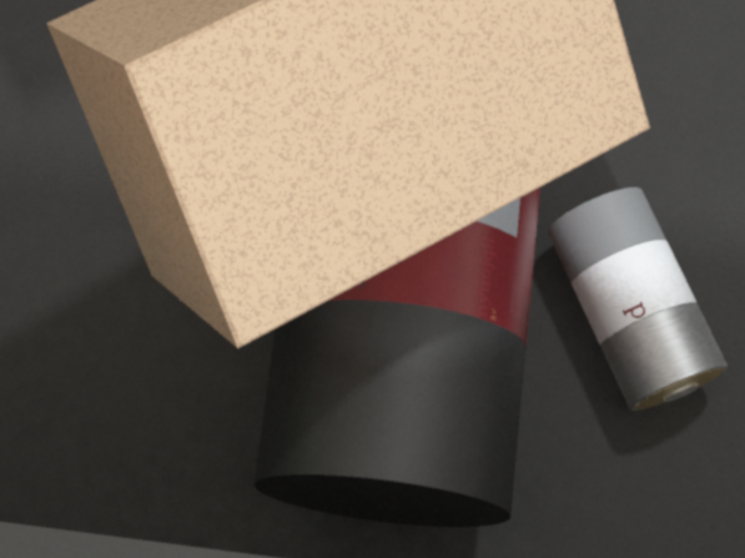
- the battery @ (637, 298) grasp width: 0.025 metres.
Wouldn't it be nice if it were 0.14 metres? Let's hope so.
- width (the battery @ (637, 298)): 0.025 metres.
